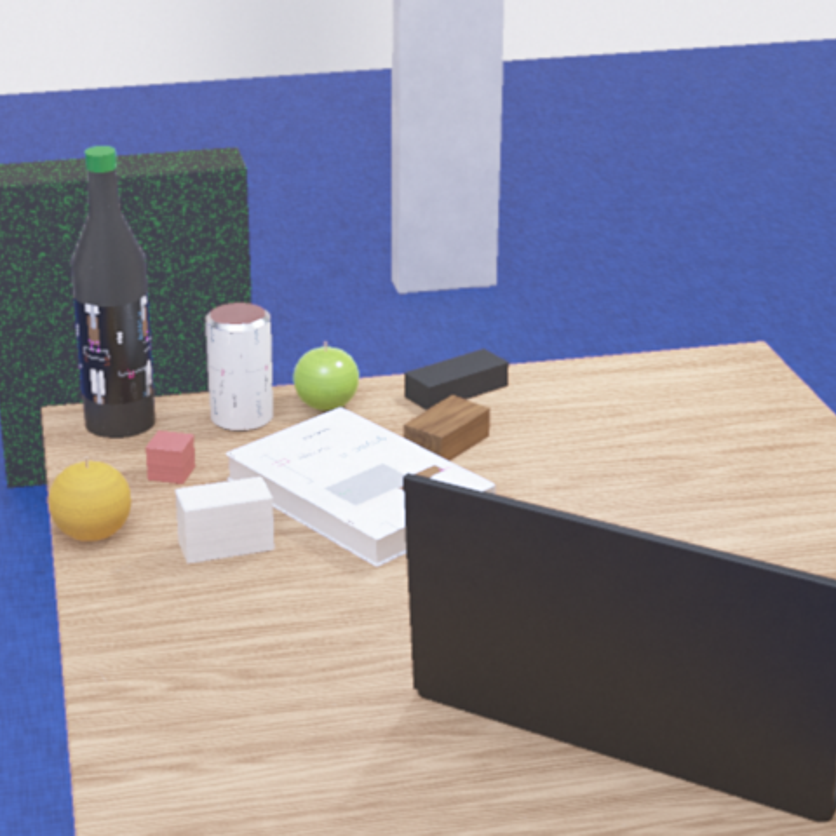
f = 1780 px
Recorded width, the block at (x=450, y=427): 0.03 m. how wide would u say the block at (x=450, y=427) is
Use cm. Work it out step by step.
Real span ≈ 3.0 cm (from the question)
So the width is 3.0 cm.
